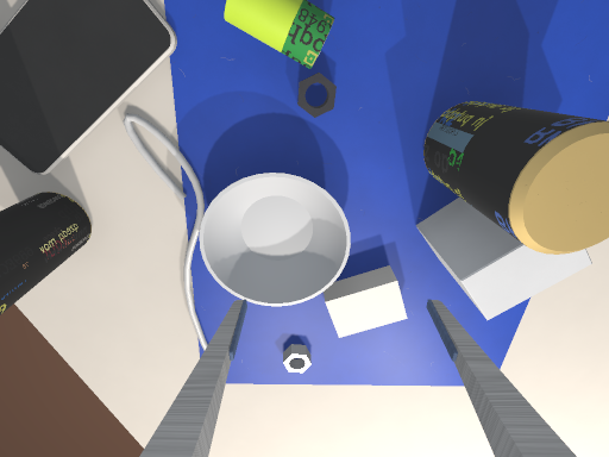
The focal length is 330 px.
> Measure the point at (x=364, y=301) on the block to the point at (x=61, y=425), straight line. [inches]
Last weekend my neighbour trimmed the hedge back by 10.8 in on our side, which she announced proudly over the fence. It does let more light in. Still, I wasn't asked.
82.7 in.
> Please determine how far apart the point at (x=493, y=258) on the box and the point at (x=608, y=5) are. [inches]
7.6 in.
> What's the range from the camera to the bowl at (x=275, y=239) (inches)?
11.4 in.
